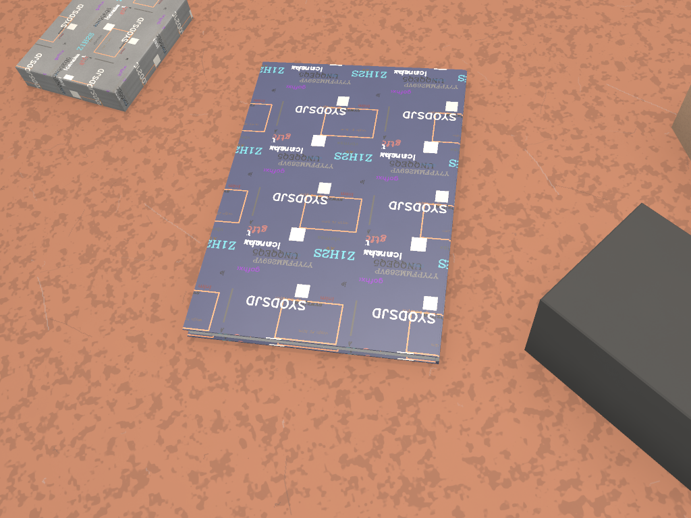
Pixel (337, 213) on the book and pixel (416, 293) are 0.079 m apart.
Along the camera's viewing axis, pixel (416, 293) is 0.42 m out.
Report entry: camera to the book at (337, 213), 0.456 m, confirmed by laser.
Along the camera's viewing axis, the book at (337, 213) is 0.456 m out.
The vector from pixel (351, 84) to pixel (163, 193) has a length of 0.16 m.
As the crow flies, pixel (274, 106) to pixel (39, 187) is 0.183 m.
